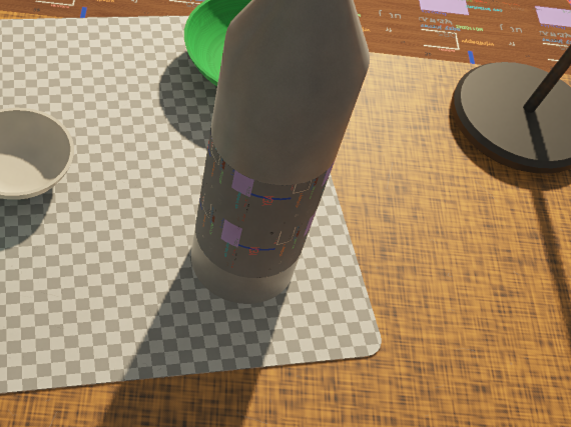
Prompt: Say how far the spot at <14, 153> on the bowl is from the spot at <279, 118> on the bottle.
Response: 0.317 m

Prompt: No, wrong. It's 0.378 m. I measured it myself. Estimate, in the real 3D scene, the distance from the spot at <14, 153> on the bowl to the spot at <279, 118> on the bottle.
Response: 0.378 m

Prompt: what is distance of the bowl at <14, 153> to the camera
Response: 0.807 m

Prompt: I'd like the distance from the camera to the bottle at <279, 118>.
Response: 0.554 m

